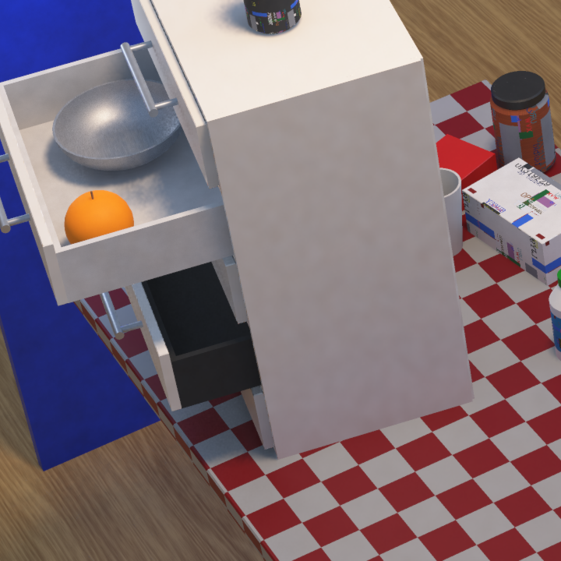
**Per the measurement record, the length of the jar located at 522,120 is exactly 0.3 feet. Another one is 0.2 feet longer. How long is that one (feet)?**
Going by the figure you gave, it's 0.5 feet.

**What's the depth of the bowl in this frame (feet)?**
8.8 feet.

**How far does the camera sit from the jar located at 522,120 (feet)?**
The camera is 9.4 feet from the jar located at 522,120.

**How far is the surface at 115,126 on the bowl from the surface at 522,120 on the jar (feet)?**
1.4 feet

